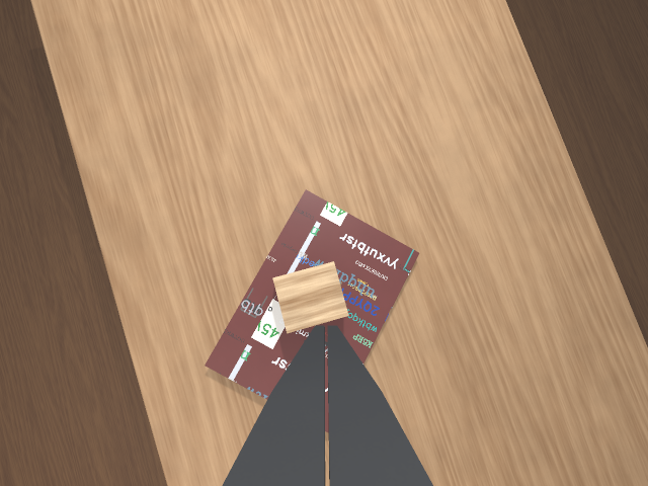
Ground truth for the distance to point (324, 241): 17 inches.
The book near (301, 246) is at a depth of 16.9 inches.
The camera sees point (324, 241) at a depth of 17 inches.
